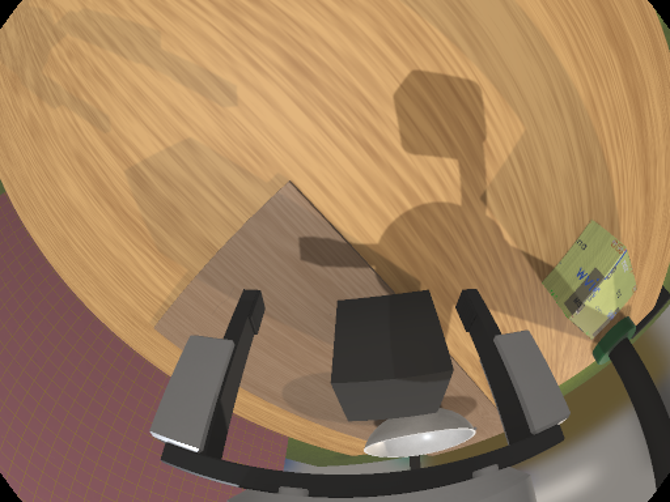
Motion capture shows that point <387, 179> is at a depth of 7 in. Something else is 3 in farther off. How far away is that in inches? It works out to 10 in.
